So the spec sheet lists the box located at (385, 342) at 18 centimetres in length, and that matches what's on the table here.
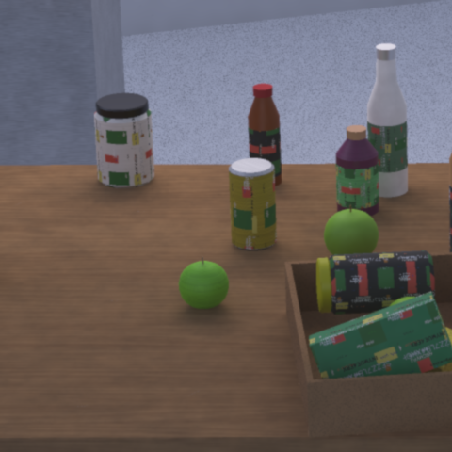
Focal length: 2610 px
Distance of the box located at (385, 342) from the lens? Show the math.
True span = 18.0 cm, as given
Edge pixels: (319, 371), (443, 326)
Span in the image = sqrt((443 - 319)**2 + (371 - 326)**2) = 132 px
Distance = focal length * true span / span in the image = 2610 * 18.0 / 132 = 355.9 cm
